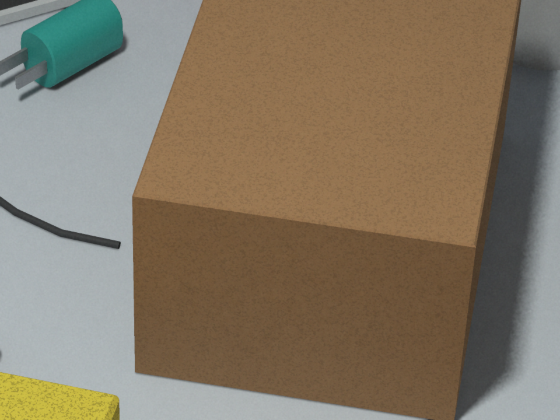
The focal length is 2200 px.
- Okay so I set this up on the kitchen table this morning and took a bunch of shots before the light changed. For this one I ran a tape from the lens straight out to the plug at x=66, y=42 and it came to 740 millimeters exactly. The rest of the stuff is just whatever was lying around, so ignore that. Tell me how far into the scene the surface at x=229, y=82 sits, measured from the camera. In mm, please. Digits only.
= 643
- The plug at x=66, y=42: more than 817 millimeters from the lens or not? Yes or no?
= No.
